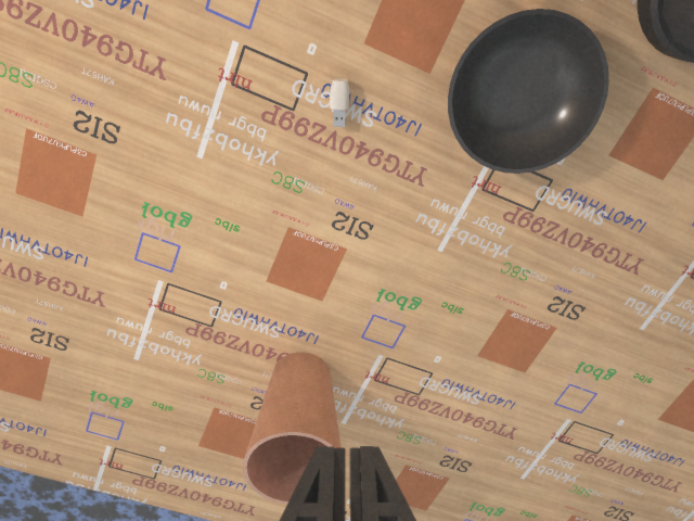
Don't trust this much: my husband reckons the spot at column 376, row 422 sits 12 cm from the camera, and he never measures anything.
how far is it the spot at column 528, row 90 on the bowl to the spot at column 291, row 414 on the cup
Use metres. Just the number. 0.281
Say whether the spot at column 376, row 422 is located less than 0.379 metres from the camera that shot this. No.
